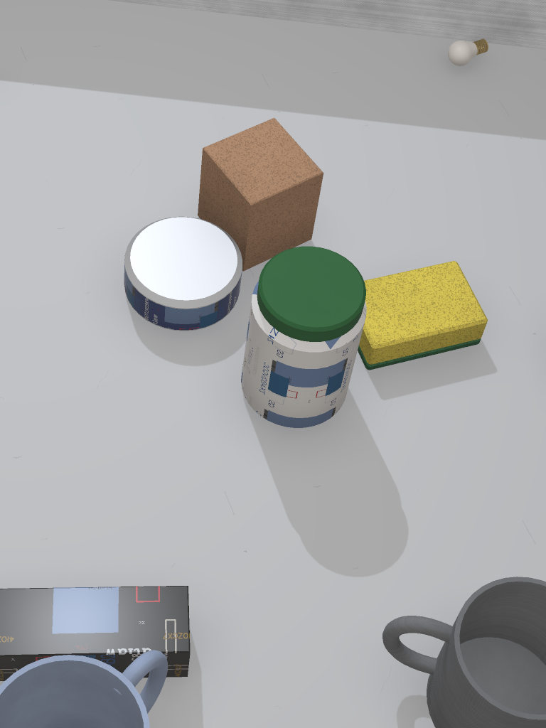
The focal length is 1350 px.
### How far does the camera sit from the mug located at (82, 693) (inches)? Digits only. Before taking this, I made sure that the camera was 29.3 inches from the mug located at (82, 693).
29.3

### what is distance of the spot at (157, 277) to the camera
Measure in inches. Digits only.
37.7

